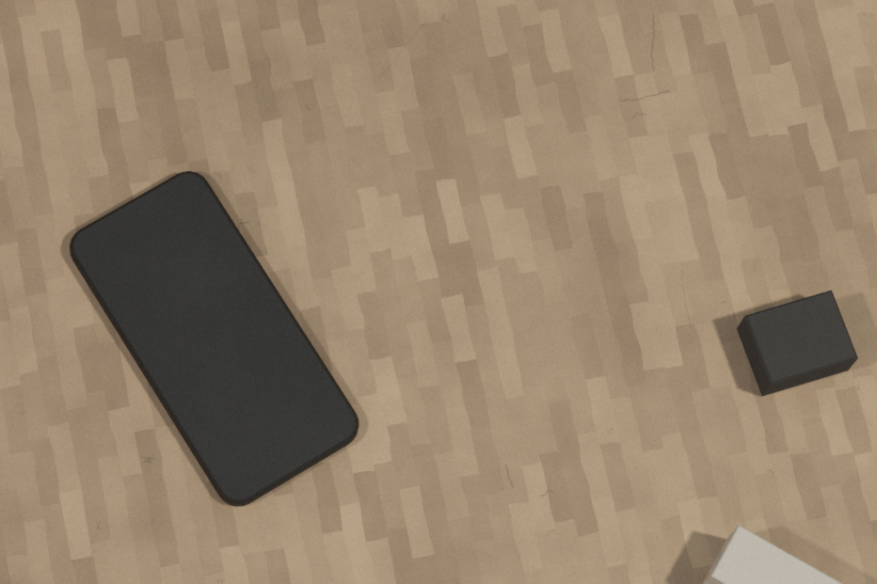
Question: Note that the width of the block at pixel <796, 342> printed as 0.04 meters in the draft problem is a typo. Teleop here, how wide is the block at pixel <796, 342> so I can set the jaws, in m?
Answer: roughly 0.05 meters

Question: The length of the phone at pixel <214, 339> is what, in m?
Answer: roughly 0.16 meters

